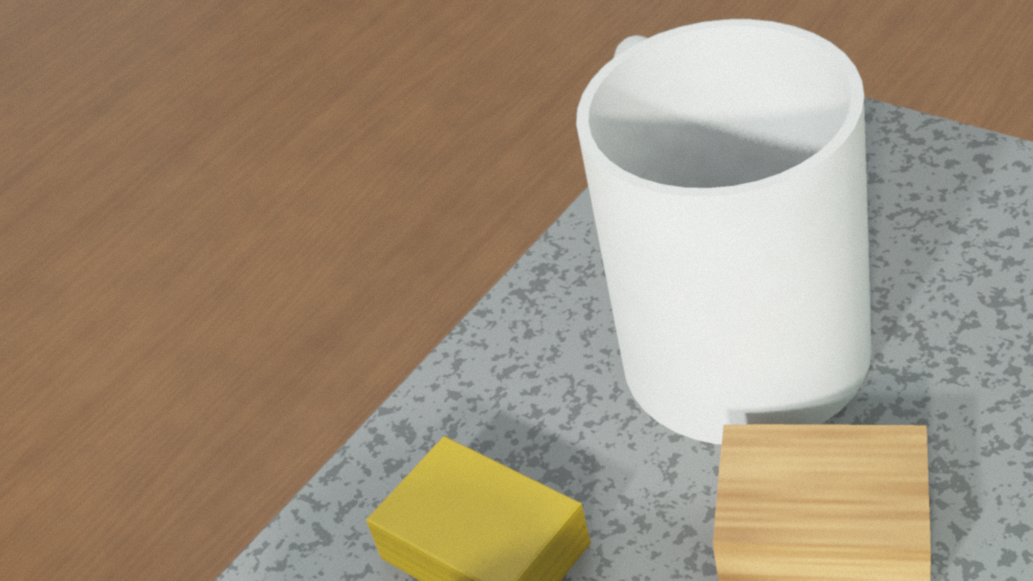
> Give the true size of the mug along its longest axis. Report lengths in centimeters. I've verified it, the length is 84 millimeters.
8.4 cm
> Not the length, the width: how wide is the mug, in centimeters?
5.3 cm
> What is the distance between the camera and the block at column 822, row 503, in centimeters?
29 cm
